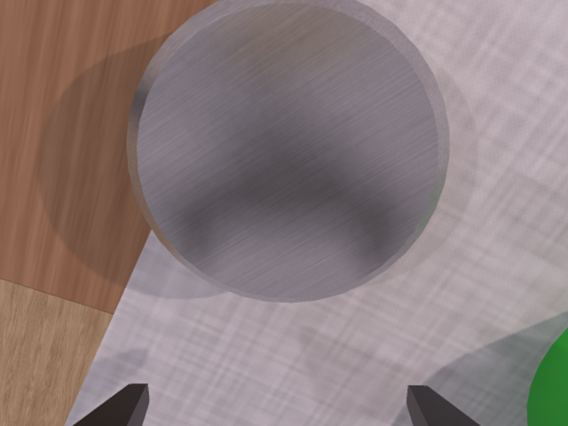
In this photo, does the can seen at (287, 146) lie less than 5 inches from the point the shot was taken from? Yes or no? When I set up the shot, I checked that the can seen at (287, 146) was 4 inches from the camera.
Yes
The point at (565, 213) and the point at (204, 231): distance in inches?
4 inches
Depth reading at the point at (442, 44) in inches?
5 inches
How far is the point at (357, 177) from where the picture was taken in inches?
4 inches
